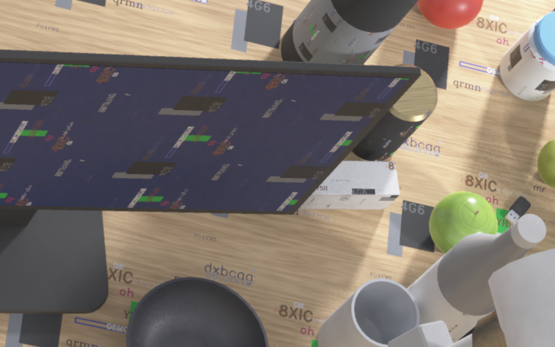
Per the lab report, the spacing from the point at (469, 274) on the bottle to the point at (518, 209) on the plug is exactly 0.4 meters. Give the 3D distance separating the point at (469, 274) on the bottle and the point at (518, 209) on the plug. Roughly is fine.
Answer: 0.4 meters.
